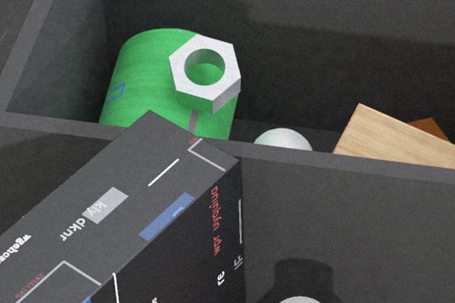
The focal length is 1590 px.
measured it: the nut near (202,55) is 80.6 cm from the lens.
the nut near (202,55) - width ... 3.3 cm
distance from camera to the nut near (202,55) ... 80.6 cm
